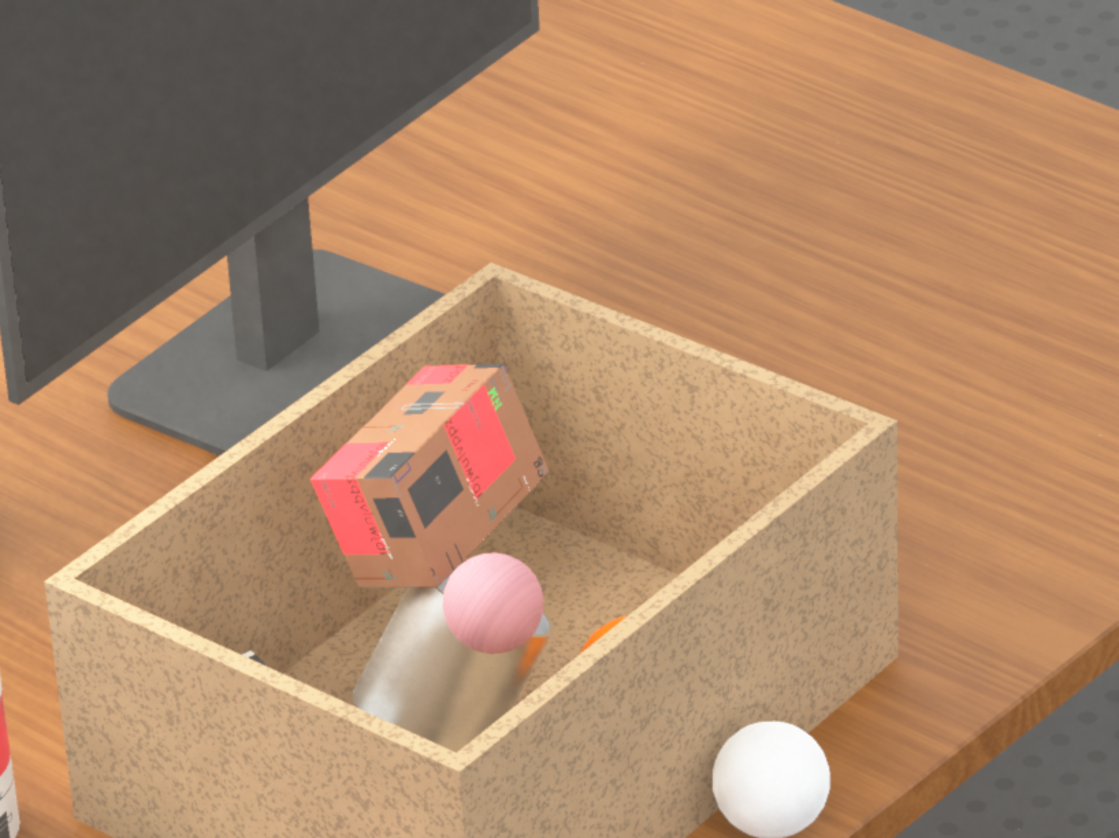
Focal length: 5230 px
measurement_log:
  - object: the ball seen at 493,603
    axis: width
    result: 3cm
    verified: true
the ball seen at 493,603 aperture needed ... 3cm
